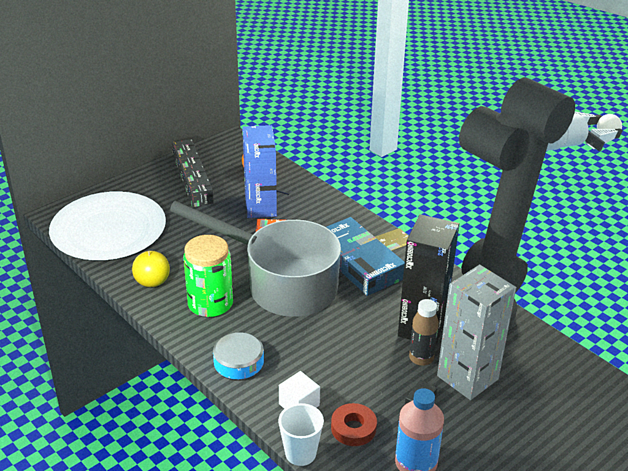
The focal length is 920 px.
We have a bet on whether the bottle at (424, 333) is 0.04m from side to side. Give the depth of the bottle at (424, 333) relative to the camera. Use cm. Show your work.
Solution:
Actual size: about 4.1 cm
Endpoints: (412, 331), (436, 333)
Size in the image = sqrt((436 - 412)^2 + (333 - 331)^2) = 24 px
Depth = focal length * actual size / size in the image = 920 * 4.1 / 24 = 157.2 cm
